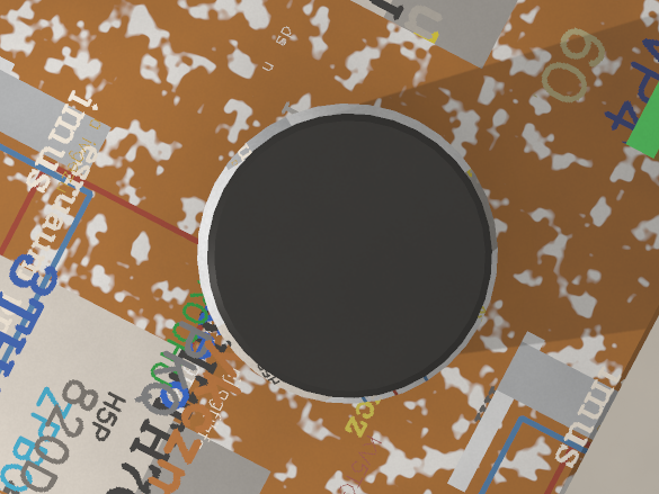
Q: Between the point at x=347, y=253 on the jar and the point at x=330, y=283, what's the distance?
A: 0.9 centimetres
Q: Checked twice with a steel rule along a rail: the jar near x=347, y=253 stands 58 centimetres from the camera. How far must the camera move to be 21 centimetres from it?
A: 37 centimetres
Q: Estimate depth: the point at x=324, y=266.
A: 58 centimetres
